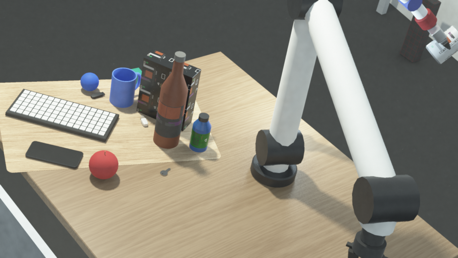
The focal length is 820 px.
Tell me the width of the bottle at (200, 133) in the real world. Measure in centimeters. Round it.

about 5 centimetres

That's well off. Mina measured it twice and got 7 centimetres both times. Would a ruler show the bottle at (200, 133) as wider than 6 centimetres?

yes

